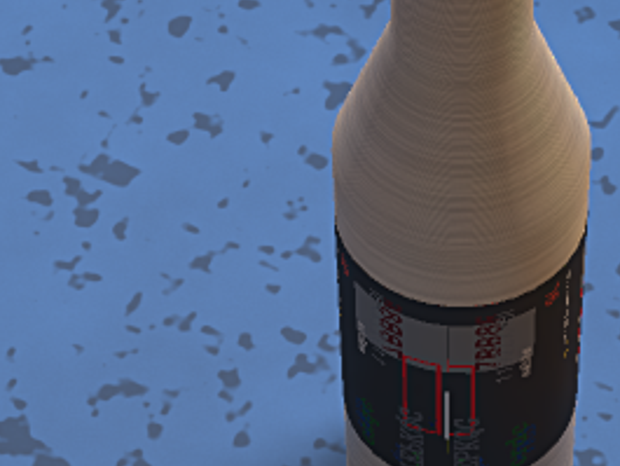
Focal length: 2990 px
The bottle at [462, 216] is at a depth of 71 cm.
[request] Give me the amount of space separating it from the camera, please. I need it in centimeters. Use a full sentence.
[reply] In camera coordinates, the bottle at [462, 216] has a depth of 71 centimetres.
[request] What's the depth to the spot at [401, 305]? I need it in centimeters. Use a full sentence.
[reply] The depth at the spot at [401, 305] is 74 centimetres.
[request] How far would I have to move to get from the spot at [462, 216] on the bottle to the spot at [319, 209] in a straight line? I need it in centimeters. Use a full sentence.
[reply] Taking depth into account, the spot at [462, 216] on the bottle and the spot at [319, 209] are 20.3 centimetres apart.
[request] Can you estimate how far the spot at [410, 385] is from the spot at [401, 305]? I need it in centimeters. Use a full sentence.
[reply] Going straight from the spot at [401, 305] to the spot at [410, 385] covers 3.3 centimetres.
